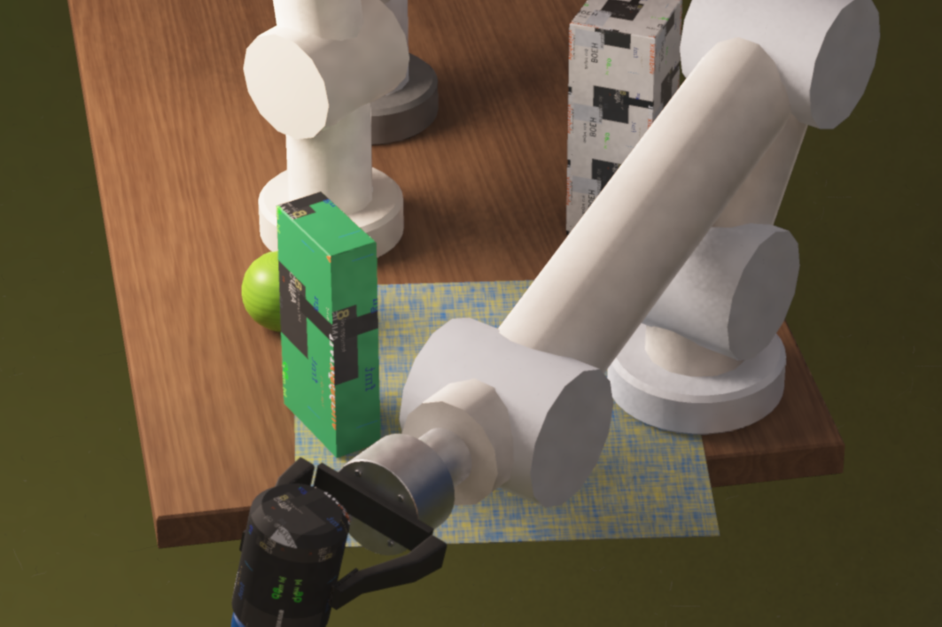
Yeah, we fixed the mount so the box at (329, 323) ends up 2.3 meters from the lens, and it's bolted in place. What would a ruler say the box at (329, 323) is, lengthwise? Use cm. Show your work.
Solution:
Distance from the camera ≈ 230.0 cm, as given
Edge pixels: (324, 195), (335, 456)
Size in the image = sqrt((335 - 324)^2 + (456 - 195)^2) = 261 px
Focal length ≈ 3260 px
Physical size = distance from the camera * size in the image / focal length = 230.0 * 261 / 3260 = 18.4 cm
